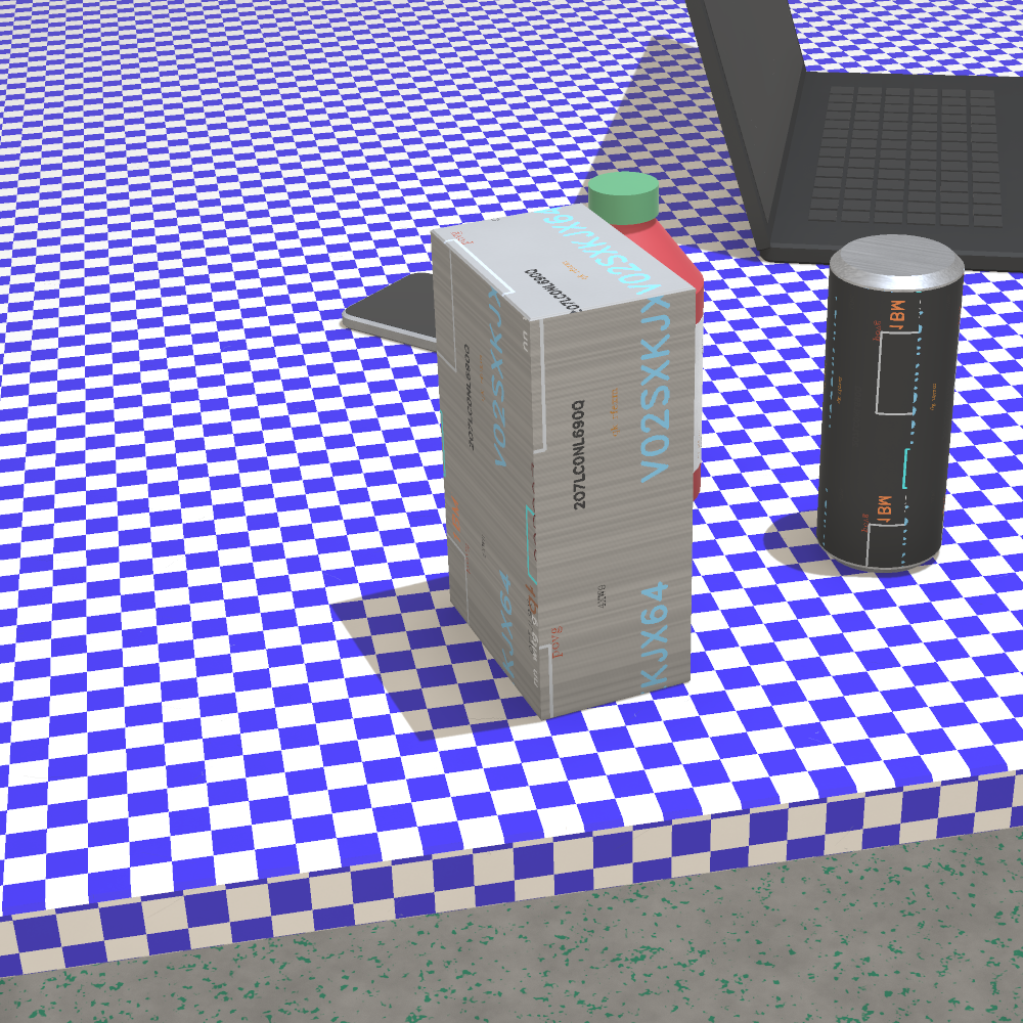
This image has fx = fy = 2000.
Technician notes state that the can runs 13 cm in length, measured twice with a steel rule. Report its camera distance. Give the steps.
True size ~ 13.0 cm (from the question)
Endpoints: (871, 571), (899, 234)
Apparent size = sqrt((899 - 871)**2 + (571 - 234)**2) = 338 px
Depth = focal length * true size / apparent size = 2000 * 13.0 / 338 = 76.9 cm
